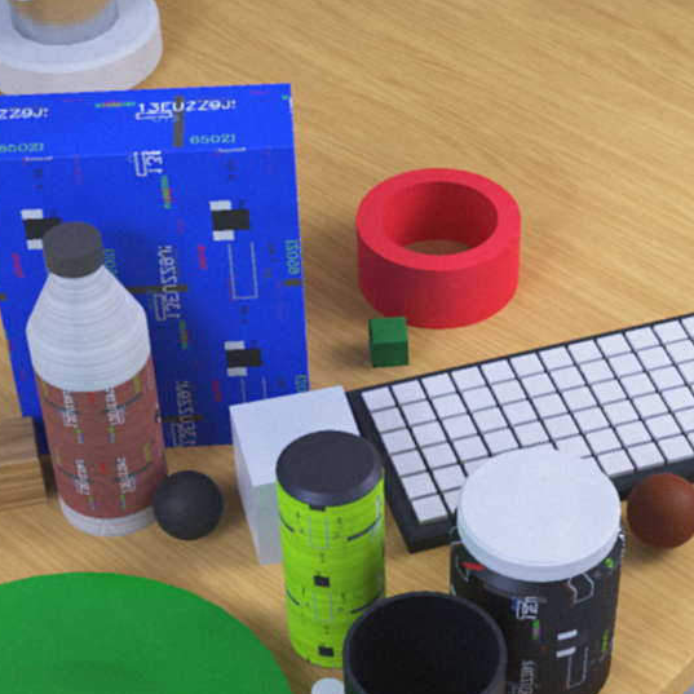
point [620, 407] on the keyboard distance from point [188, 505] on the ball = 0.27 meters
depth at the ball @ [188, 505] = 1.07 meters
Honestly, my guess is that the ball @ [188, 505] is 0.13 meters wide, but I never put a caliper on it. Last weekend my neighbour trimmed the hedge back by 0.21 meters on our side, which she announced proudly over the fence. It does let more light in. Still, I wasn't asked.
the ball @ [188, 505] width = 0.04 meters
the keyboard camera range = 1.15 meters
